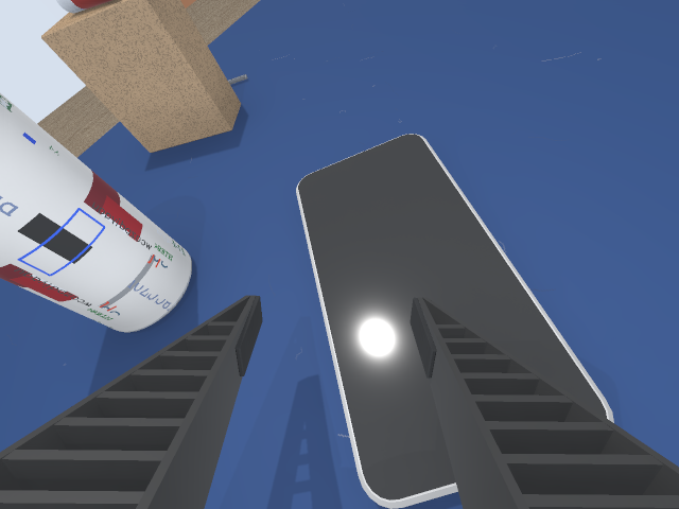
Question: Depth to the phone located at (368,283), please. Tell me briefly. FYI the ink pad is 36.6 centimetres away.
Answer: Relative to the camera, the phone located at (368,283) sits at a depth of 13.6 centimetres.

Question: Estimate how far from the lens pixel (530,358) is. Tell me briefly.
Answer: Along the camera's viewing axis, pixel (530,358) is 10.4 centimetres out.

